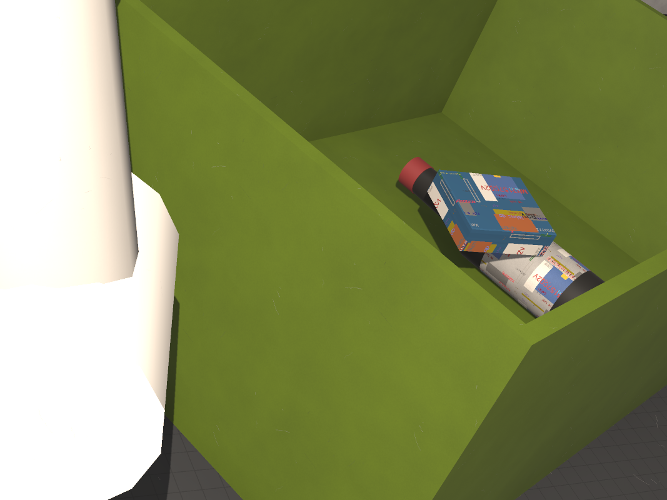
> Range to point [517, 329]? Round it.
50 centimeters
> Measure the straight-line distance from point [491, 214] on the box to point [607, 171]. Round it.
27 centimeters
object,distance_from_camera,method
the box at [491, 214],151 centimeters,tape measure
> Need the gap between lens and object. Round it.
151 centimeters
